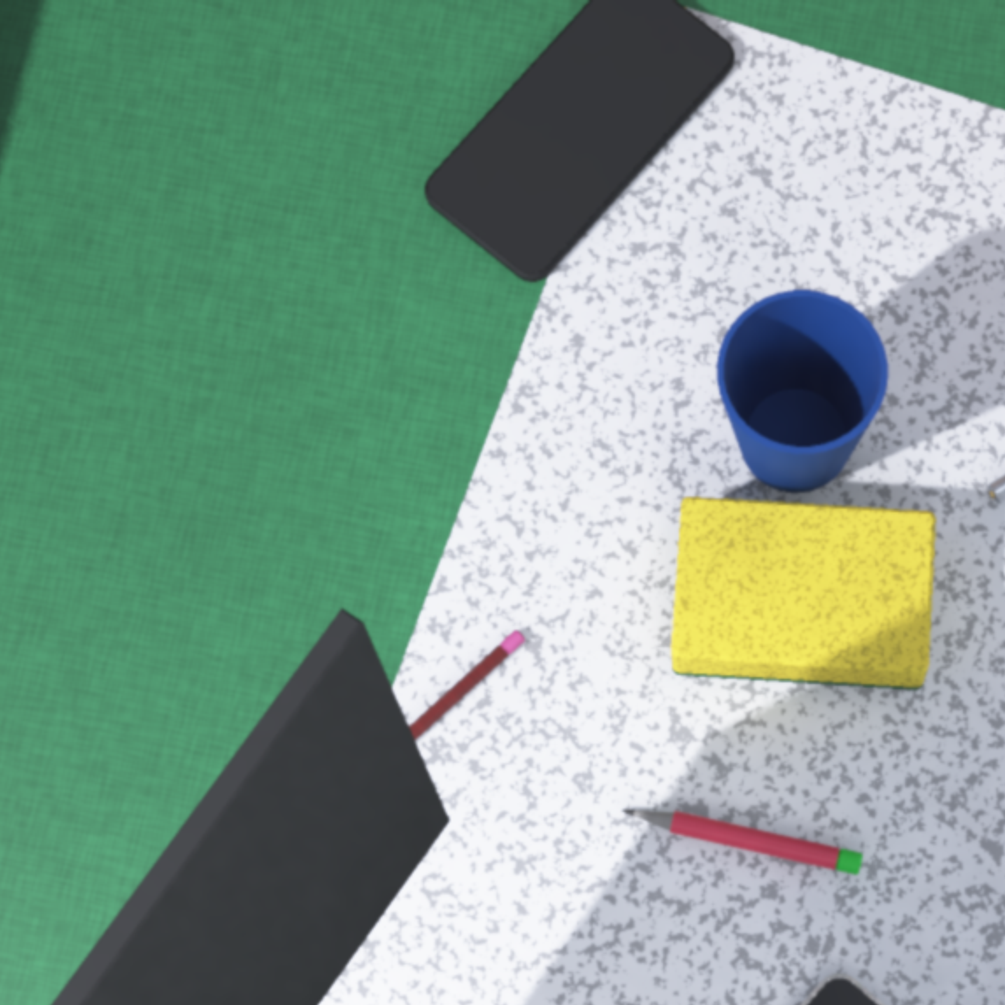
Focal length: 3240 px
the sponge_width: 0.08 metres
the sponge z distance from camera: 1.41 metres
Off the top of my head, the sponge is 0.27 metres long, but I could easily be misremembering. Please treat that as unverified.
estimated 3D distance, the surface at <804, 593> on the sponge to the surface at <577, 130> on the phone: 0.25 metres
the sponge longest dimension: 0.11 metres
